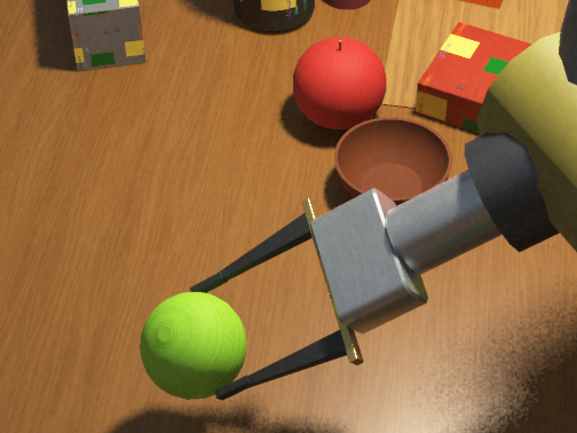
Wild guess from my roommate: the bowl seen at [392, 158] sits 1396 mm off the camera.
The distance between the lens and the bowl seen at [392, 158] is 1135 mm.
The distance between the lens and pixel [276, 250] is 896 mm.
